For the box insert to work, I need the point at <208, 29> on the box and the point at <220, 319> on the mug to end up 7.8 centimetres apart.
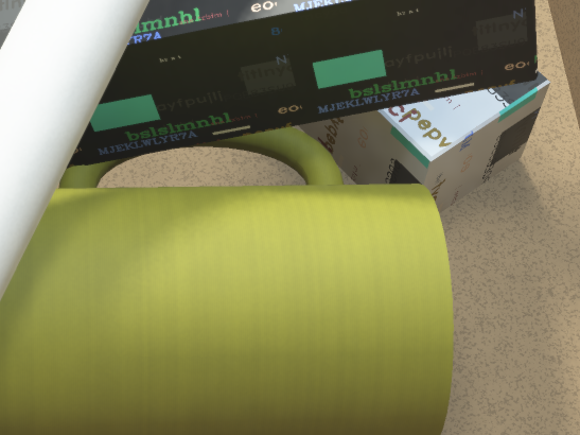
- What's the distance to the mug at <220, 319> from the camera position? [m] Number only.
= 0.353
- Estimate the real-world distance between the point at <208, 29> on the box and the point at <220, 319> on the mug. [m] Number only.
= 0.069
